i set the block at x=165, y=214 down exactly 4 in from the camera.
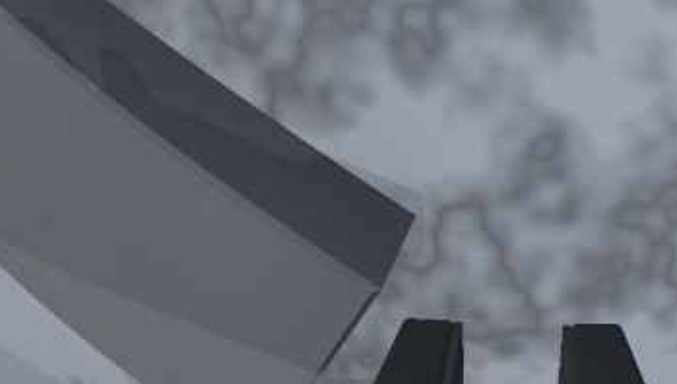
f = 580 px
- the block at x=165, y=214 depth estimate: 4 in
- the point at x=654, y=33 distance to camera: 4 in
